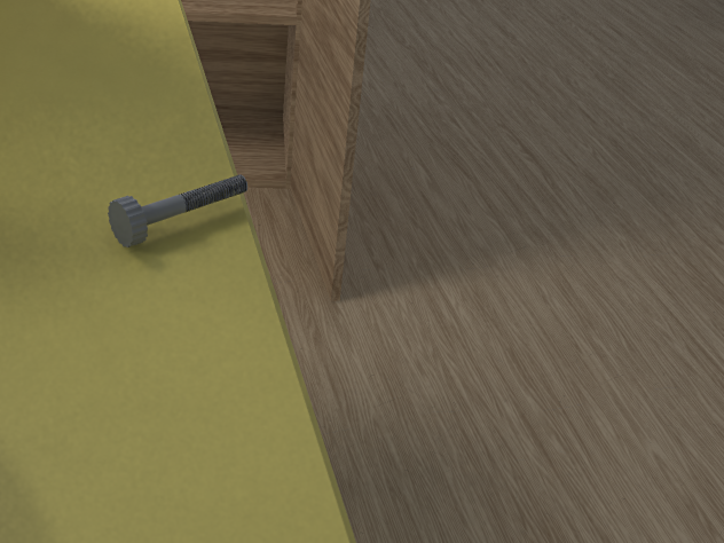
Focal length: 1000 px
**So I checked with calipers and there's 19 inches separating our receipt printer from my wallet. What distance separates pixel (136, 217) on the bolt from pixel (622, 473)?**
43.2 inches

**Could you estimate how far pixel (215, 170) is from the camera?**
13 inches

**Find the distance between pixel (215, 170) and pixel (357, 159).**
61.4 inches

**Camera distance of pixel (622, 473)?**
50.1 inches

